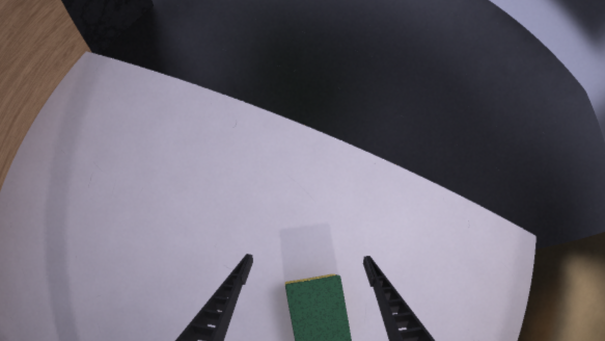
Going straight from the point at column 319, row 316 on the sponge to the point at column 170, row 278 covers 18.1 cm.
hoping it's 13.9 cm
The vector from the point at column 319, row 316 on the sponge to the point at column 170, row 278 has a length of 18.1 cm.
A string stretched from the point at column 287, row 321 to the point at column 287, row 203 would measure 14.4 cm.
